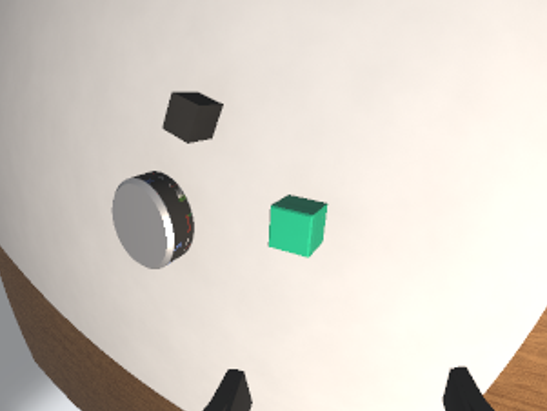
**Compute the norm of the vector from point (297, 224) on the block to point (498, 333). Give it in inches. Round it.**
7

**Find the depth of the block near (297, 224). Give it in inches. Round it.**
8

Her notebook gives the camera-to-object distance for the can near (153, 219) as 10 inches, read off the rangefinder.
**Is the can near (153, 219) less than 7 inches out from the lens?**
nope

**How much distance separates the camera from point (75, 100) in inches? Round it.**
13

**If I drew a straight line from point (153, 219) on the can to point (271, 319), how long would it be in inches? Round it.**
5

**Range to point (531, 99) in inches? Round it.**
5

